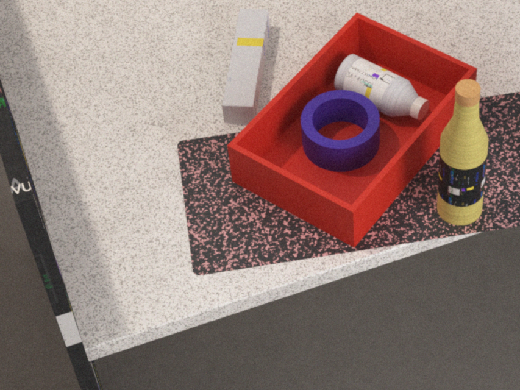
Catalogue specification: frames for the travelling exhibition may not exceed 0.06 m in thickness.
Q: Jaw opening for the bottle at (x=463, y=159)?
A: 0.06 m
